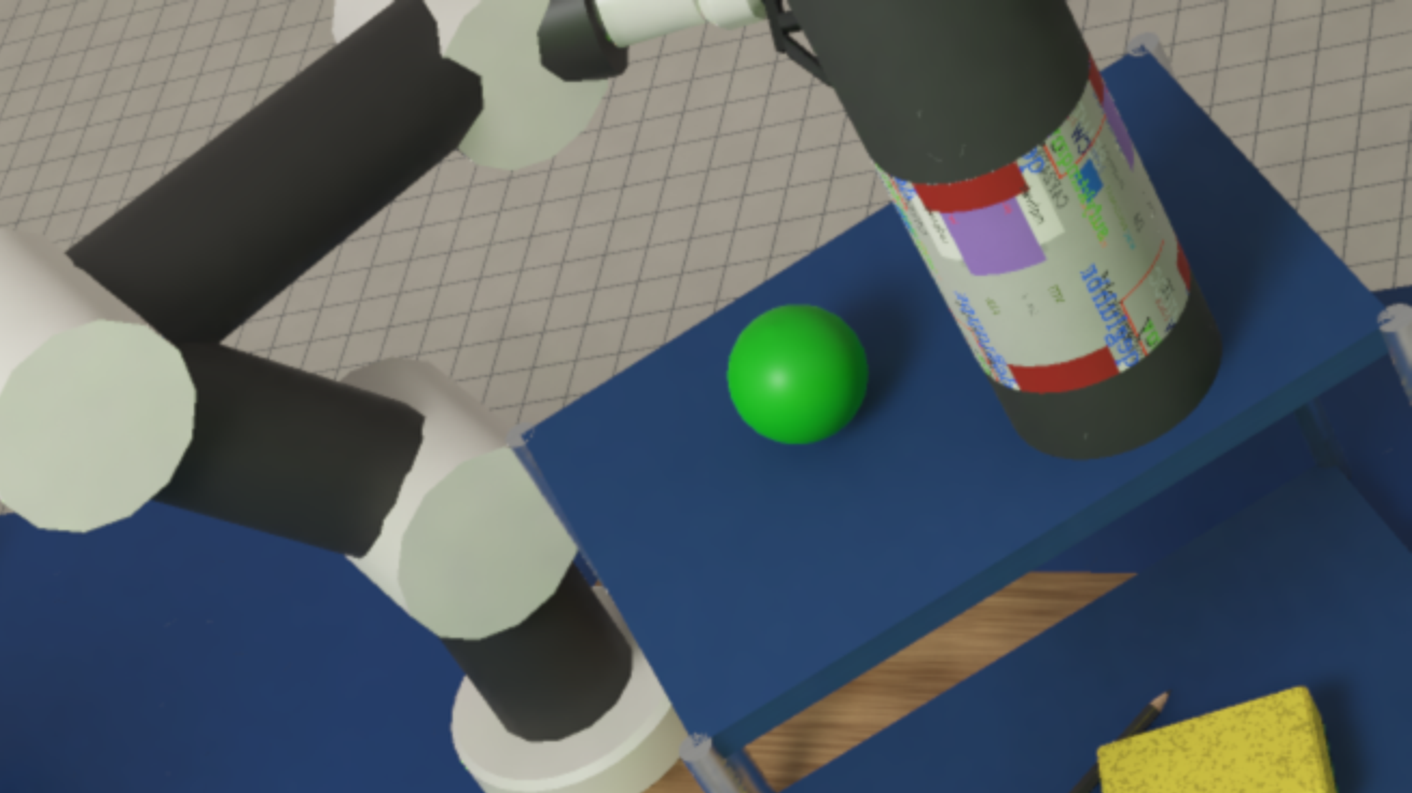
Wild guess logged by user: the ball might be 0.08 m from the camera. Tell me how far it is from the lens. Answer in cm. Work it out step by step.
Actual span ≈ 5.5 cm
Edge pixels: (749, 423), (846, 325)
Span in the image = √((846 - 749)² + (423 - 325)²) = 138 px
Focal length ≈ 3710 px
Distance from the camera = focal length × actual span / span in the image = 3710 × 5.5 / 138 = 147.9 cm
